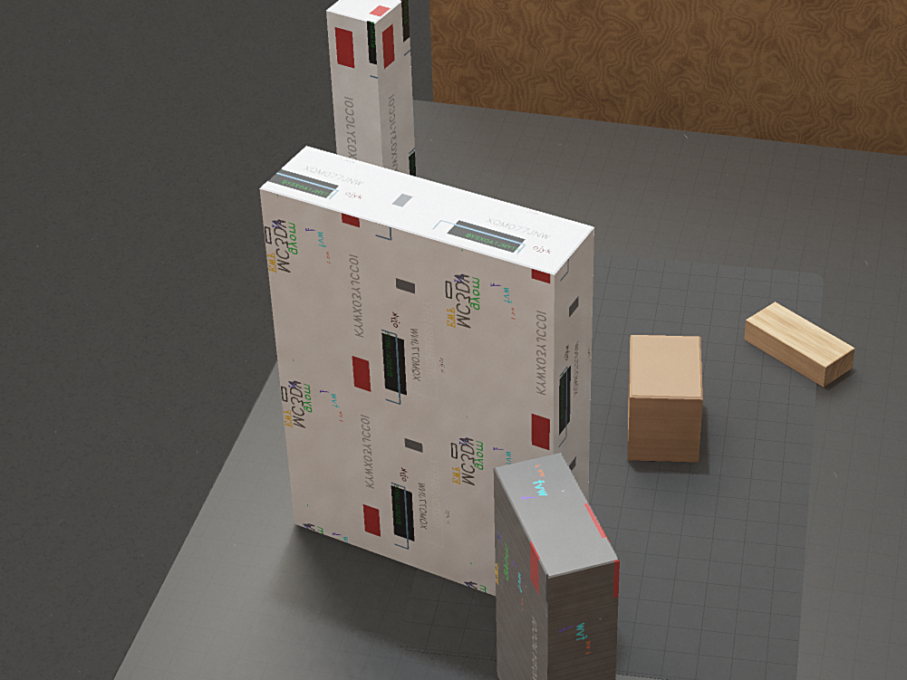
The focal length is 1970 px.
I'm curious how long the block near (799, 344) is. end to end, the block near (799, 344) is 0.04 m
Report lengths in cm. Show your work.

Real size ~ 4.0 cm (given)
There's nothing to calculate: the length is 4.0 cm.
